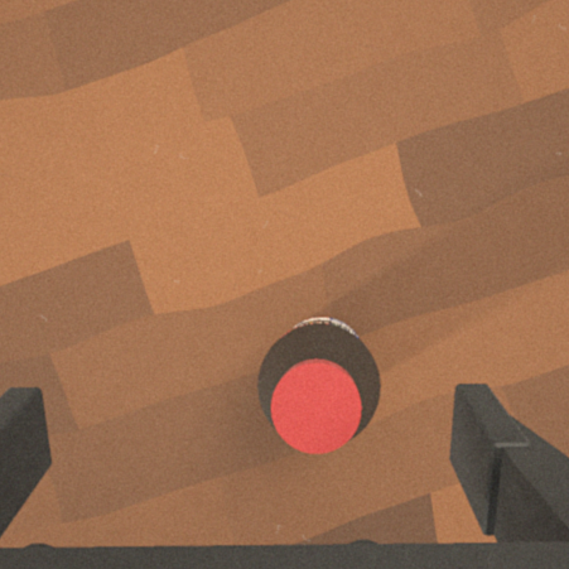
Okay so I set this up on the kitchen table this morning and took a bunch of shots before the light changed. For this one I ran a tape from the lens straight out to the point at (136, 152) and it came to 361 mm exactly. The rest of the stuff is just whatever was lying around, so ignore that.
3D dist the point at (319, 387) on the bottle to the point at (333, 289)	164 mm
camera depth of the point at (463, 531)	338 mm
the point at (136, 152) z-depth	361 mm
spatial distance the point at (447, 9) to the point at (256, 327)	231 mm
